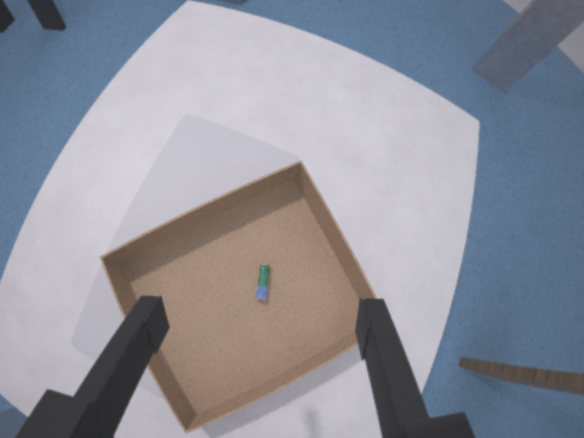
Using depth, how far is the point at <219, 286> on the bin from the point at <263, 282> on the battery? 6.3 centimeters
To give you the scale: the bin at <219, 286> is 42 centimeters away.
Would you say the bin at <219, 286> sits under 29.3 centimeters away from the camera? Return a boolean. False
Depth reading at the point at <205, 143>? 48.2 centimeters
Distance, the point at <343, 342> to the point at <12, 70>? 265.4 centimeters
